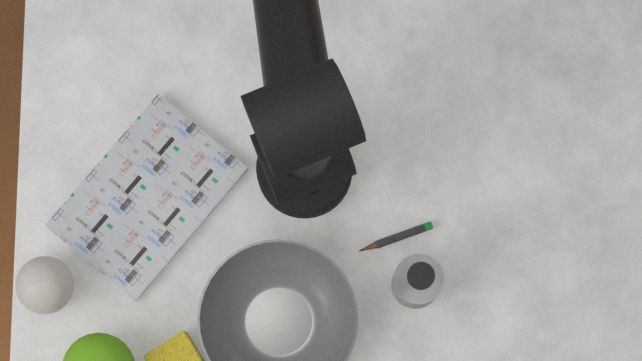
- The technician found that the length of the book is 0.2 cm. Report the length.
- That 0.2 cm doesn't fit this picture. I'd estimate 0.2 m.
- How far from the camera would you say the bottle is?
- 1.68 m
